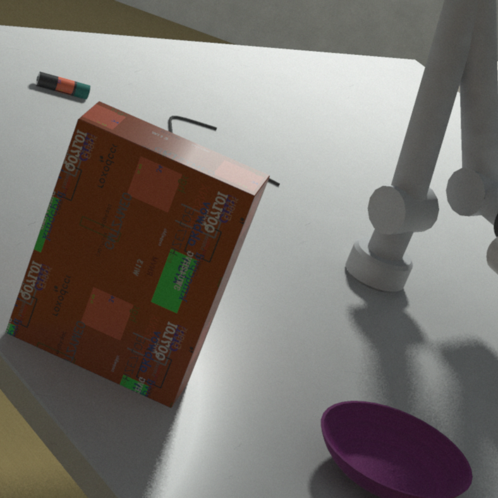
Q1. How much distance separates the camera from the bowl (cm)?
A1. 173 cm, roughly.

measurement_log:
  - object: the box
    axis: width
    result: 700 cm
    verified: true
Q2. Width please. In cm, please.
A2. Roughly 17 cm. The 700 cm figure must have the wrong number or unit.

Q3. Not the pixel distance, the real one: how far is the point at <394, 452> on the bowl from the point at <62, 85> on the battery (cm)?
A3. I'd say 73 cm.

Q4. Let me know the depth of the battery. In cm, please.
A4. Its depth is about 224 cm.

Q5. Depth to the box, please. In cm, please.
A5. I'd estimate 163 cm.

